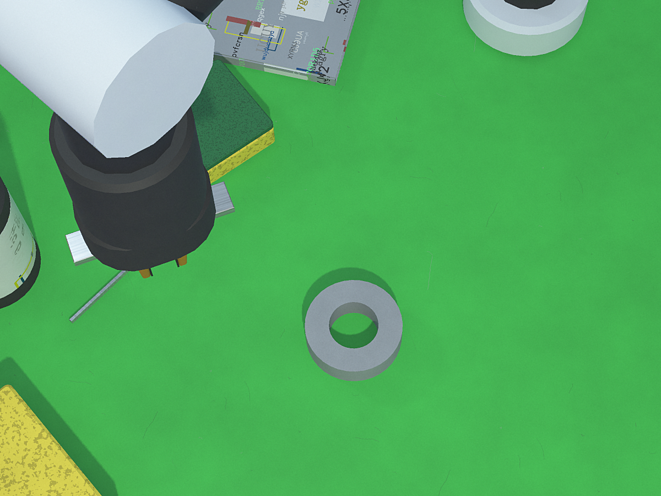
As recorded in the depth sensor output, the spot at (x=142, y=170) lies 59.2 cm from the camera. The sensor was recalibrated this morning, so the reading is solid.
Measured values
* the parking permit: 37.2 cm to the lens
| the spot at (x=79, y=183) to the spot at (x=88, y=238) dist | 7.1 cm |
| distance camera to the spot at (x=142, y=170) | 59.2 cm |
